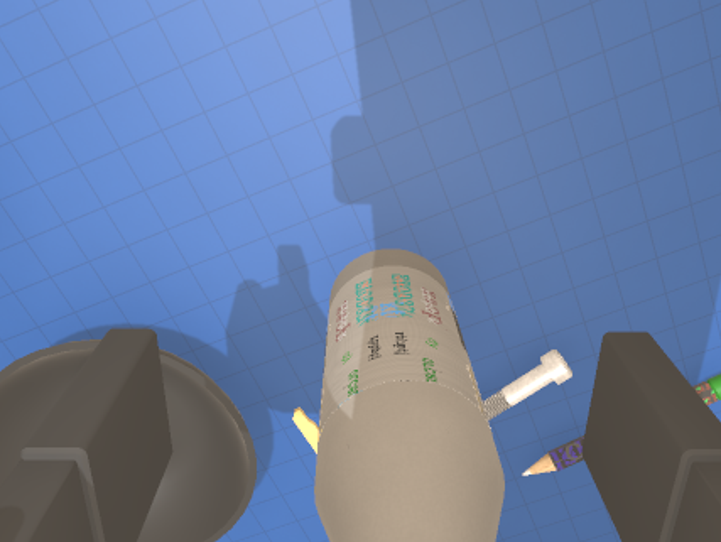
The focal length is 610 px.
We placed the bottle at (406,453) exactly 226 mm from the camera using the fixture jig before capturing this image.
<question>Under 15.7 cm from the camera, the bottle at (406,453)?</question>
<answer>No.</answer>
